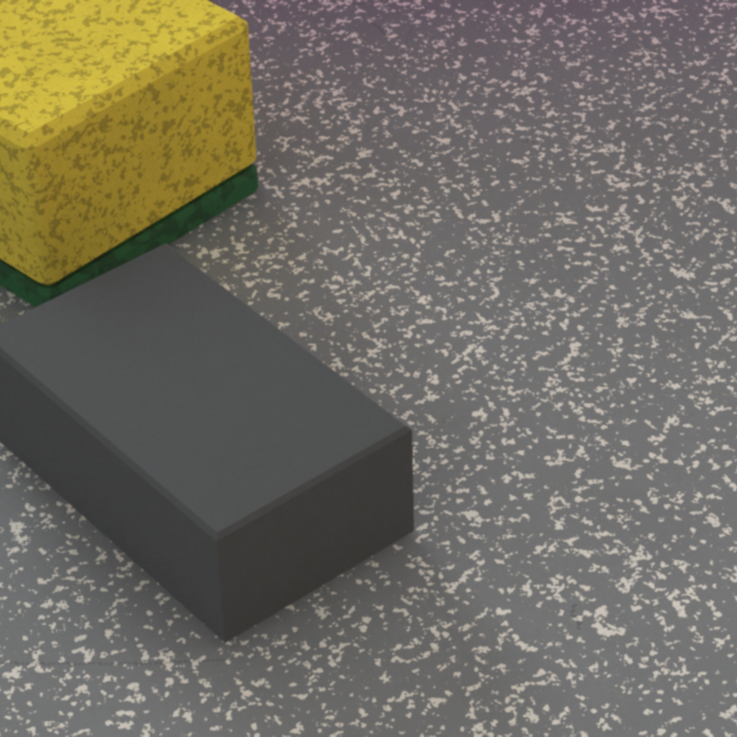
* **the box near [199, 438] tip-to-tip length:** 0.071 m.
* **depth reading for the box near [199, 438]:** 0.418 m.
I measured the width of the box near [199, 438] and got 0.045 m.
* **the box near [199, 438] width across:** 0.045 m.
